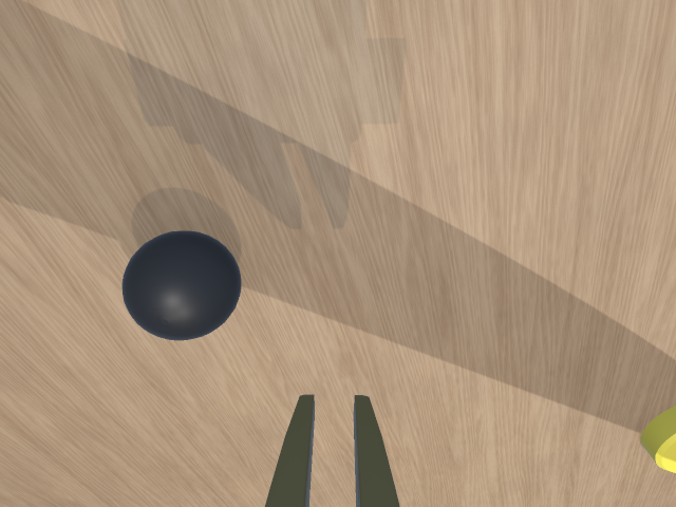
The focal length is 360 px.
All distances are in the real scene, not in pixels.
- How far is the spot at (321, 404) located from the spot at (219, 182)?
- 193 millimeters
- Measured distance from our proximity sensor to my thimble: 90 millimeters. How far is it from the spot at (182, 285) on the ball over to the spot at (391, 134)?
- 123 millimeters
